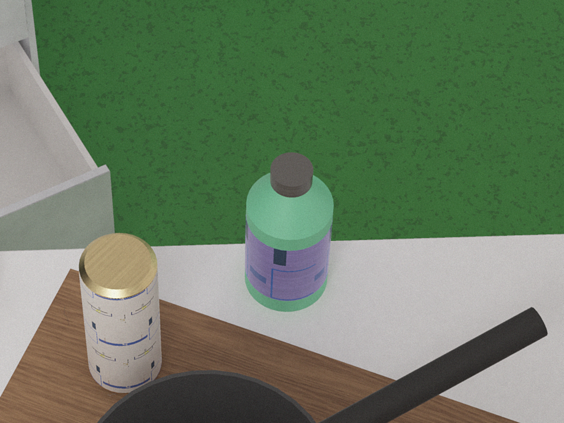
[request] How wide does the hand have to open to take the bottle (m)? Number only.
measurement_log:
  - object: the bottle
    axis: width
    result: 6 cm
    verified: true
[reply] 0.06
